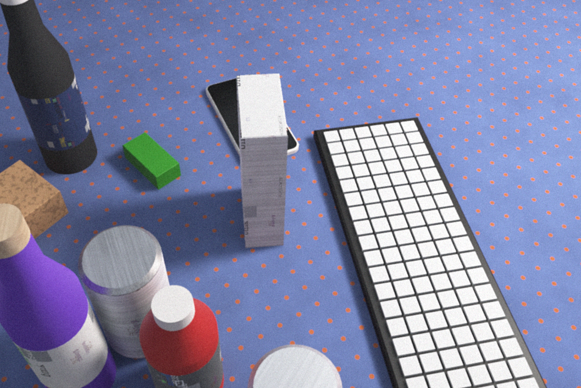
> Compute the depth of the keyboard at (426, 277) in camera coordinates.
0.612 m
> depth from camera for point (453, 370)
0.553 m
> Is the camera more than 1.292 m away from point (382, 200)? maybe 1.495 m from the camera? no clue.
no
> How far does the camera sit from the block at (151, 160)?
0.688 m
